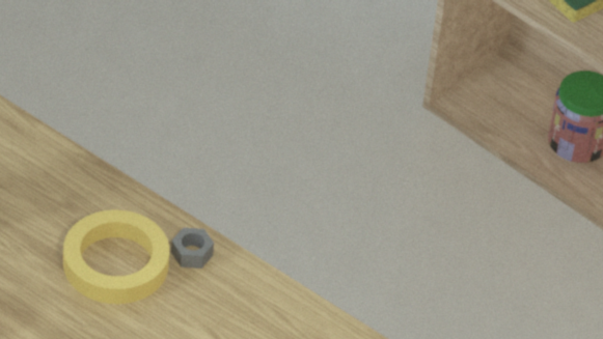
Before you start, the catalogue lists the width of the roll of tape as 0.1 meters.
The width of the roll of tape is 0.1 meters.
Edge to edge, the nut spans 0.04 meters.
